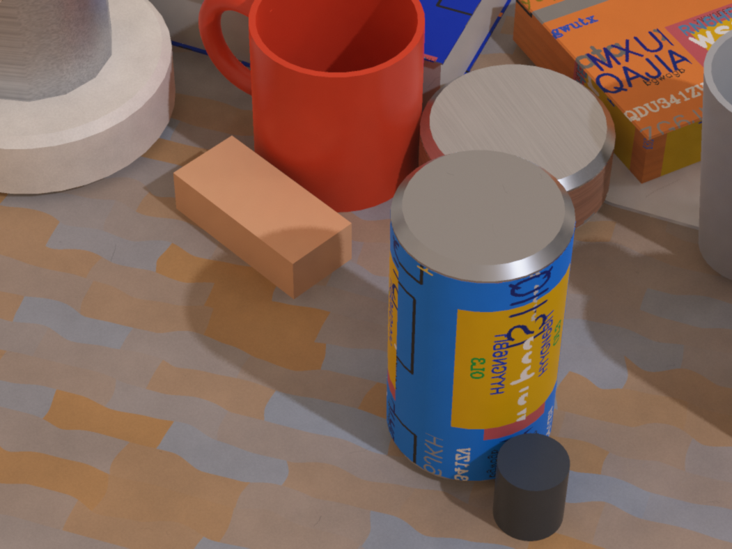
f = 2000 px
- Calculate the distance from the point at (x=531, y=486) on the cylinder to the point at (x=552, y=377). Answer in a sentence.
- It's about 44 mm.
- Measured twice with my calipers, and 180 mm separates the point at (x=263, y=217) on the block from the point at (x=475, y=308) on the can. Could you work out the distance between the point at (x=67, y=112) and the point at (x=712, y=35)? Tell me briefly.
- Straight line: 311 mm.
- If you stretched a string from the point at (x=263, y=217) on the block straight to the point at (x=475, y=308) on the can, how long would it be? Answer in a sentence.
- It comes to 180 mm.
